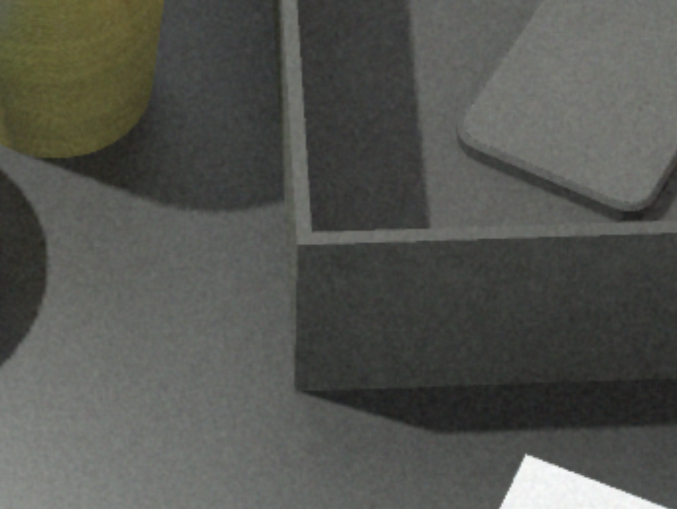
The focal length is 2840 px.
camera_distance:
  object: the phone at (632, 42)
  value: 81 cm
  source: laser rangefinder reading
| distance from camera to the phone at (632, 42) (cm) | 81 |
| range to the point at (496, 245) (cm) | 70.1 |
